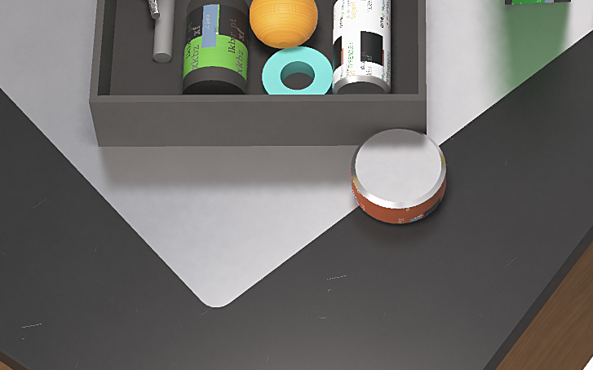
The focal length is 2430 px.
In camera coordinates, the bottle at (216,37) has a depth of 221 cm.
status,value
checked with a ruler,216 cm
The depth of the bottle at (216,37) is 216 cm.
